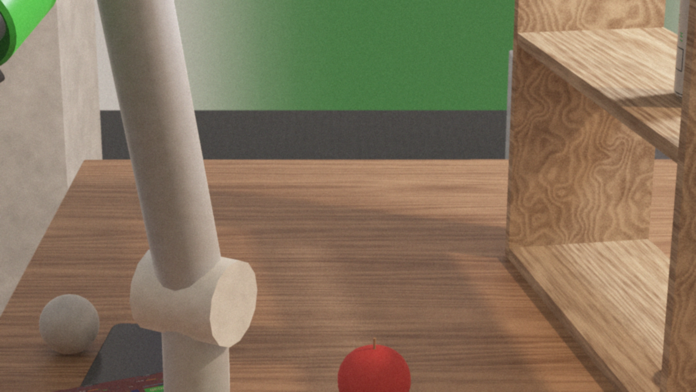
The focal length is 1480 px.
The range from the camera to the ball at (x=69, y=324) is 1.39 meters.
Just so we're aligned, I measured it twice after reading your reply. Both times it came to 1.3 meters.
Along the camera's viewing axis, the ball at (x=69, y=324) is 1.3 meters out.
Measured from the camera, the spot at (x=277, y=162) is 1.88 meters away.
